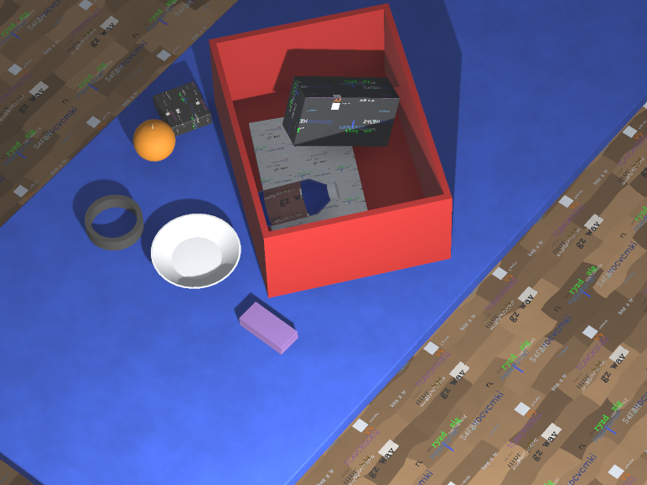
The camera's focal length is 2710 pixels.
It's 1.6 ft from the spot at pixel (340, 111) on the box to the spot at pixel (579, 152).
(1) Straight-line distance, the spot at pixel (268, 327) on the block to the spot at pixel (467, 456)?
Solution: 3 ft
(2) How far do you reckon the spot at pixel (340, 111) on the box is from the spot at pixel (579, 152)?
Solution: It comes to 1.6 ft.
